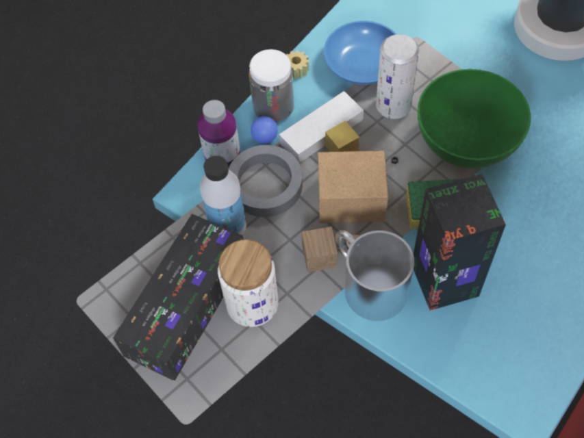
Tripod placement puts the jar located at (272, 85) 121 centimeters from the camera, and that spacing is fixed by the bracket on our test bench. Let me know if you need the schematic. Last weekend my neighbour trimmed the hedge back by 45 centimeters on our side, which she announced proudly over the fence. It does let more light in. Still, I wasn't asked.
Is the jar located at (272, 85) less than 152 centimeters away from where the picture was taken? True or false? True.
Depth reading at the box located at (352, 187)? The camera is 115 centimeters from the box located at (352, 187).
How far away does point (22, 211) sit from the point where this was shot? That's 204 centimeters.
